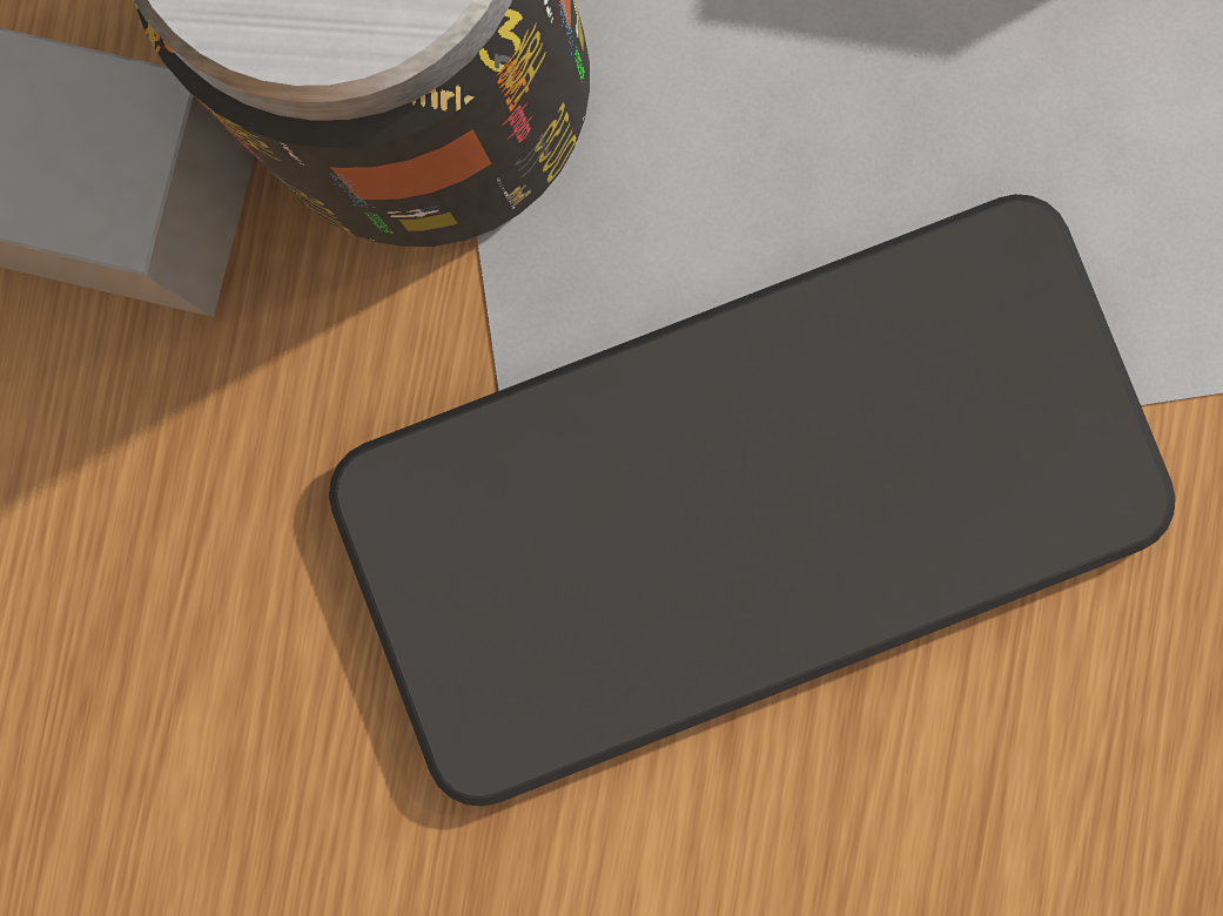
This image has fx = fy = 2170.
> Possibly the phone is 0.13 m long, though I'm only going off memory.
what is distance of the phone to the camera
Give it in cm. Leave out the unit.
41.4
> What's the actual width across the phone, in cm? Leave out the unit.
7.3
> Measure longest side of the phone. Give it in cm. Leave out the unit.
15.2
